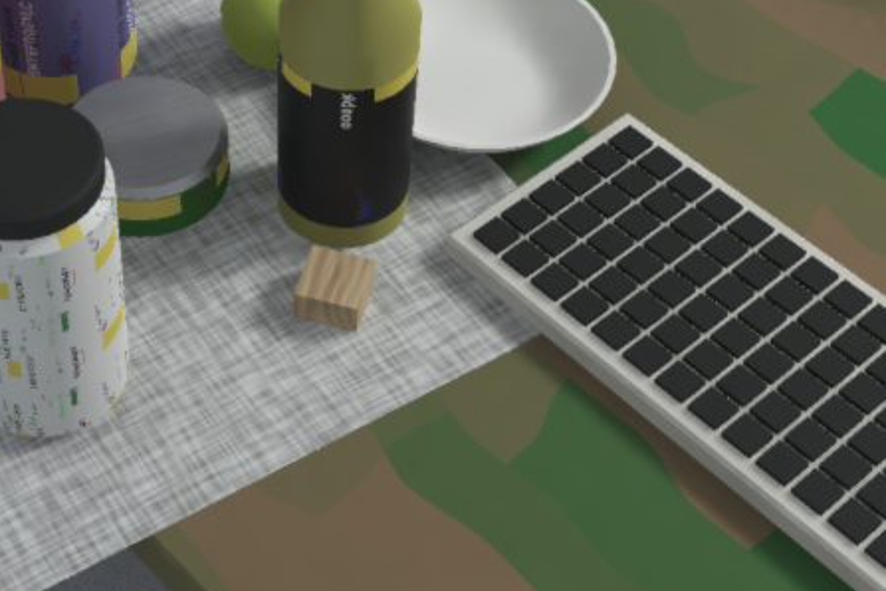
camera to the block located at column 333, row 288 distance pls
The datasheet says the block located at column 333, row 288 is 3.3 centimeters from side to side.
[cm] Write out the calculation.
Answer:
Real size = 3.3 cm (your figure)
Edges: (299, 279), (368, 297)
Size in the image = √((368 - 299)² + (297 - 279)²) = 71 px
Focal length ≈ 1890 px
Distance = focal length × real size / size in the image = 1890 × 3.3 / 71 = 87.8 cm
